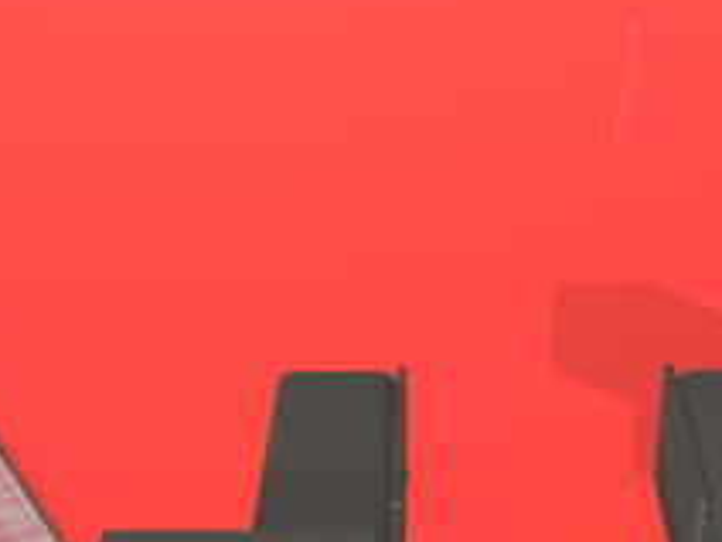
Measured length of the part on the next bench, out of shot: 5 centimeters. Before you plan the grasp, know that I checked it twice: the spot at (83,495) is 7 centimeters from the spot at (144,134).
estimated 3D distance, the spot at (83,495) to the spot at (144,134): 7 centimeters
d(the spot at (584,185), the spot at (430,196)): 2 centimeters
